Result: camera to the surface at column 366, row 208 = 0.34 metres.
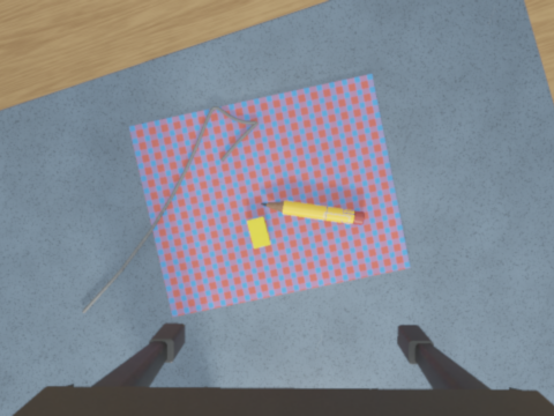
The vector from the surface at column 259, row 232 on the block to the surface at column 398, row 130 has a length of 0.133 metres.
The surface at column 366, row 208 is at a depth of 0.34 metres.
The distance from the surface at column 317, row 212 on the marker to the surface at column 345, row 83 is 0.1 metres.
